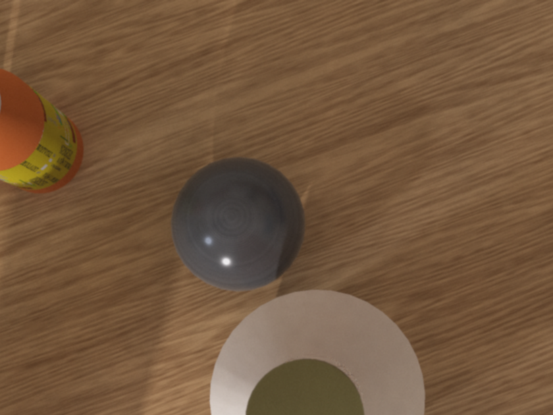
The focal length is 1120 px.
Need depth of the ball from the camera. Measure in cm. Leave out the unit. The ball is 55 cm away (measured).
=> 55
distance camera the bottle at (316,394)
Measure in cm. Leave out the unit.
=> 30
